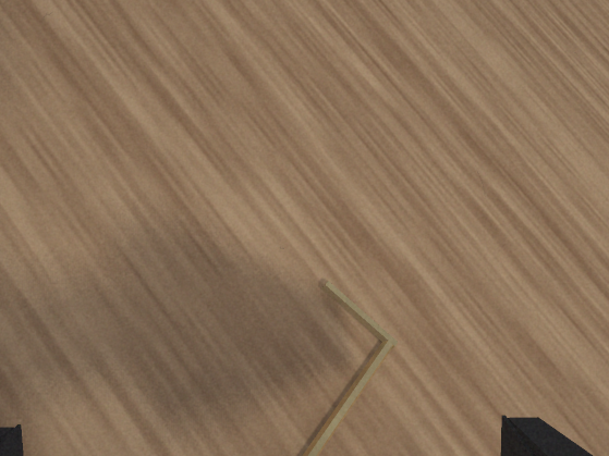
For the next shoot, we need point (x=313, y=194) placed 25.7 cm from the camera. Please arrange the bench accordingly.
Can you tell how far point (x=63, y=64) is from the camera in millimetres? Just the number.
214

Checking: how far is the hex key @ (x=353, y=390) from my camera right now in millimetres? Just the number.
196

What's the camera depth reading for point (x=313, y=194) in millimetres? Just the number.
226

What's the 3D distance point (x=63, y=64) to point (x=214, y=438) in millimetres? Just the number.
135

